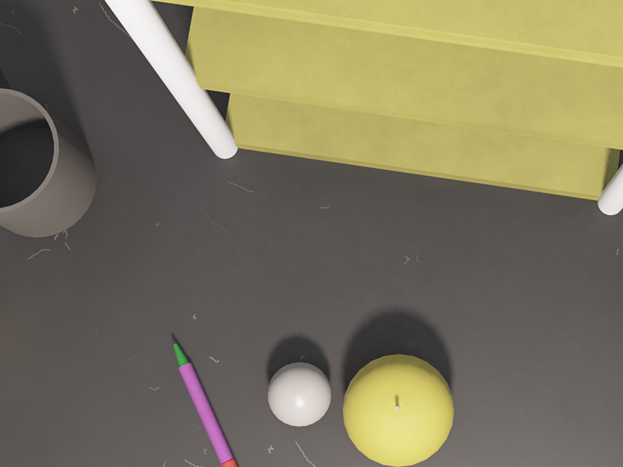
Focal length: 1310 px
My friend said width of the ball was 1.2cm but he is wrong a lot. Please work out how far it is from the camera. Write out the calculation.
True span: about 4.2 cm
Endpoints: (267, 394), (331, 394)
Span in pixels = 331 - 267 = 64 px
Depth = focal length * true span / span in pixels = 1310 * 4.2 / 64 = 86.0 cm
